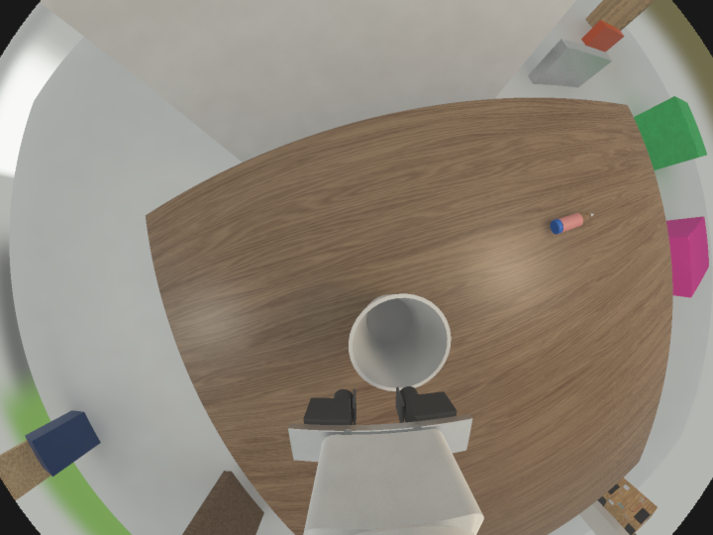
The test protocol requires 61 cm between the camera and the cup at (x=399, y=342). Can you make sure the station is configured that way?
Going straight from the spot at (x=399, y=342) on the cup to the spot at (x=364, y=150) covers 21 cm.
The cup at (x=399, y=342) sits 26 cm from the camera.
